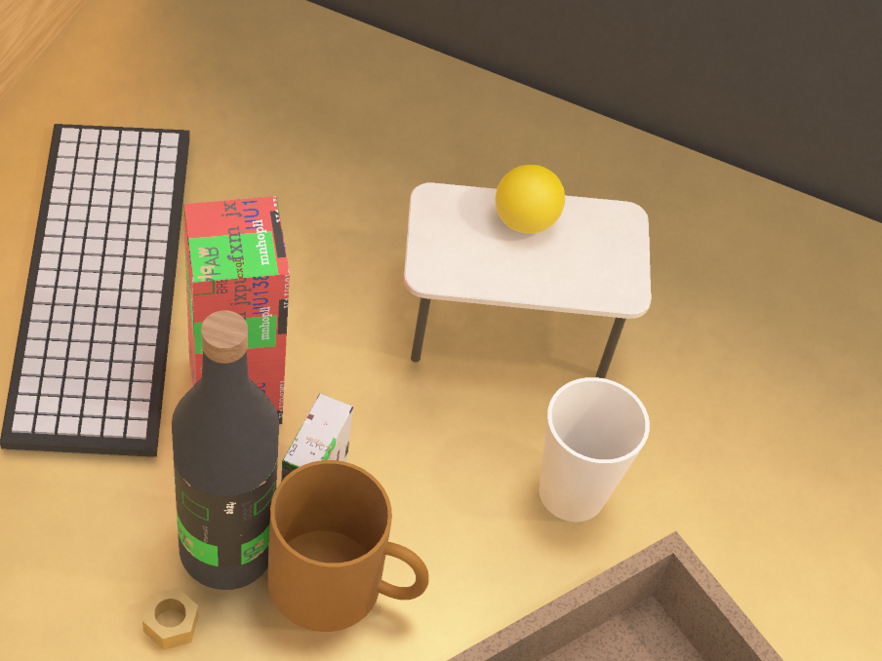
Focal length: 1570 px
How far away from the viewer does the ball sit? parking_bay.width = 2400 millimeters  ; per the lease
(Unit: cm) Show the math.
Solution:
Physical size ≈ 5.5 cm
Edges: (495, 199), (564, 199)
Size in the image = 564 − 495 = 69 px
Distance from the camera = focal length × physical size / size in the image = 1570 × 5.5 / 69 = 125.1 cm
